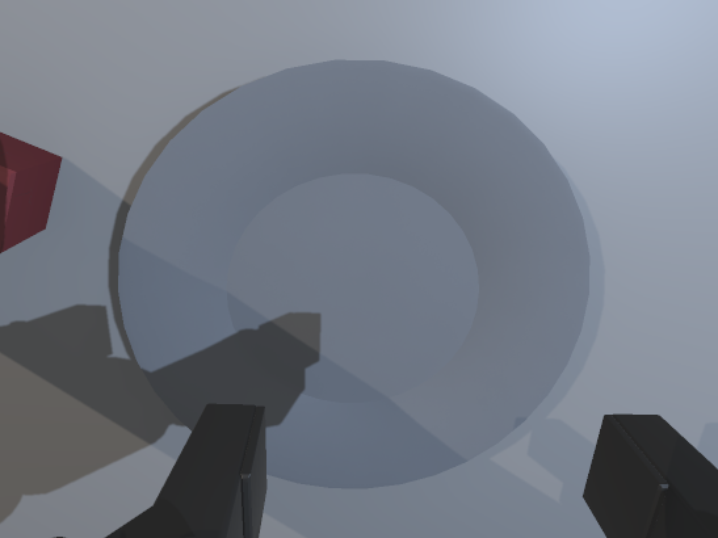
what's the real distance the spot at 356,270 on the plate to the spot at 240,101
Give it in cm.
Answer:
Roughly 8.1 centimetres in a straight line.
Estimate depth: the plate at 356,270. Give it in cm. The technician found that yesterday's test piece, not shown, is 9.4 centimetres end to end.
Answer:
About 20.8 centimetres from the camera.
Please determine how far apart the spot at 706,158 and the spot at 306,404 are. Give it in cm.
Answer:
19.5 centimetres
